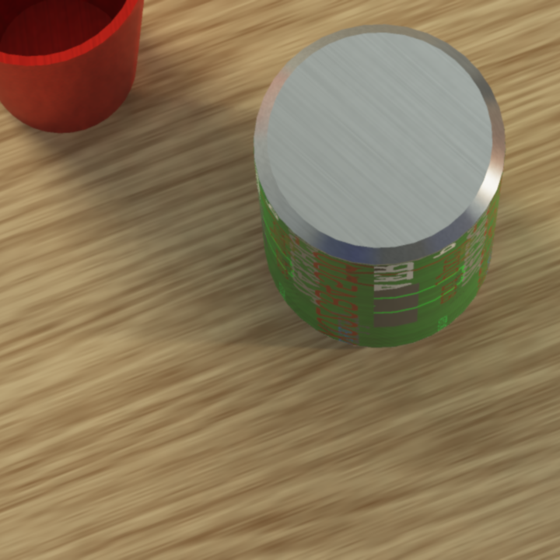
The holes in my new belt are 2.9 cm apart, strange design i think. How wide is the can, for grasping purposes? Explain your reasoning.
Depth ≈ 95.5 cm
Edges: (255, 170), (498, 201)
Size in pixels = √((498 − 255)² + (201 − 170)²) = 245 px
Focal length ≈ 3260 px
True size = depth × size in pixels ÷ focal length = 95.5 × 245 ÷ 3260 = 7.2 cm
